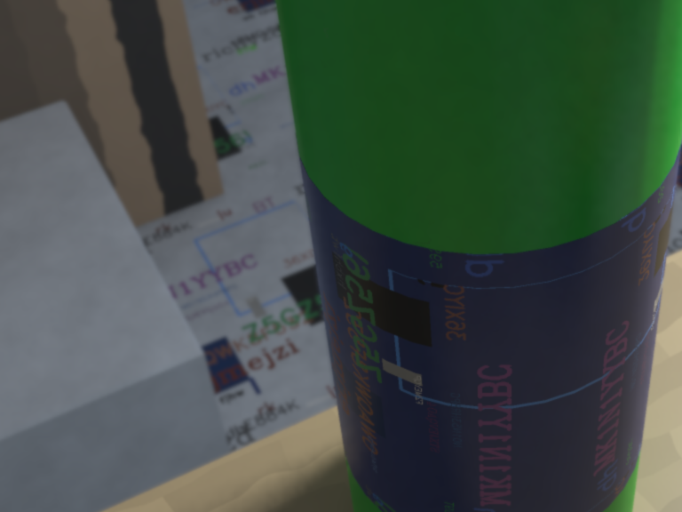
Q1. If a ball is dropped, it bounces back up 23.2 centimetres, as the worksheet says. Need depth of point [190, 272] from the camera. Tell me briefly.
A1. Approximately 175.8 centimetres.

